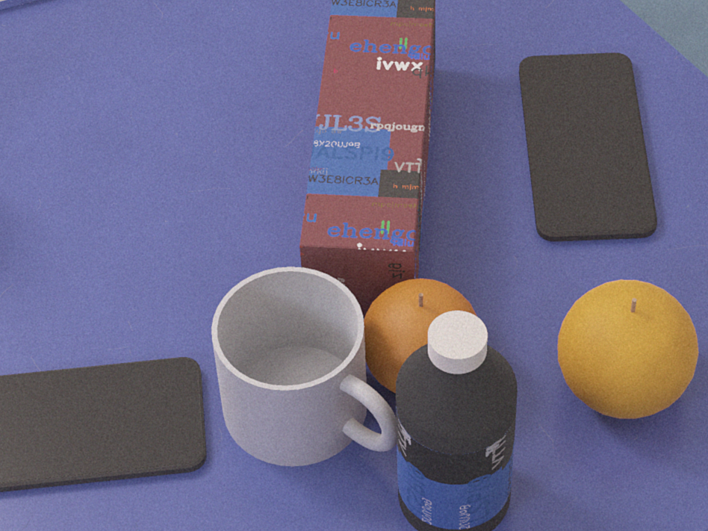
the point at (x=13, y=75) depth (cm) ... 130.5
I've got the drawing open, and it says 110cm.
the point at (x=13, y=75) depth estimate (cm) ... 110
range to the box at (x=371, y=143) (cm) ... 98.3
